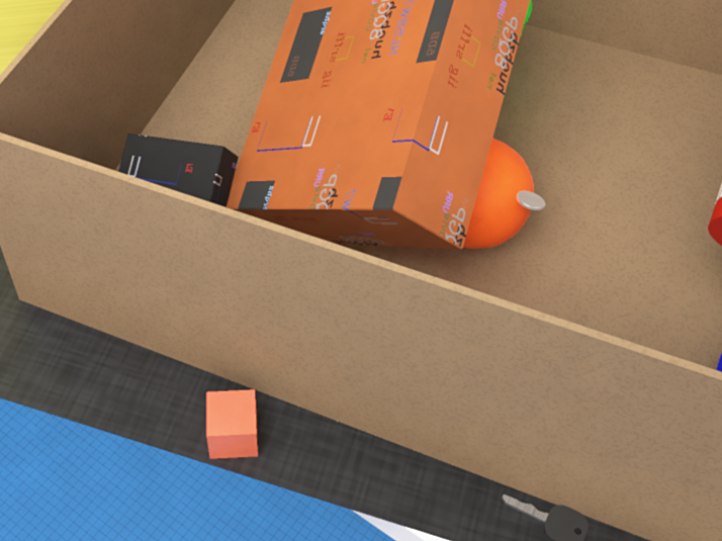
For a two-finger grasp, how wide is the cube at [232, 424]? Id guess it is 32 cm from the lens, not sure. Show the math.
Depth ~ 61.9 cm
Edges: (206, 425), (255, 423)
Size in the image = sqrt((255 - 206)**2 + (425 - 423)**2) = 49 px
Focal length ~ 1060 px
Real size = depth * size in the image / focal length = 61.9 * 49 / 1060 = 2.9 cm
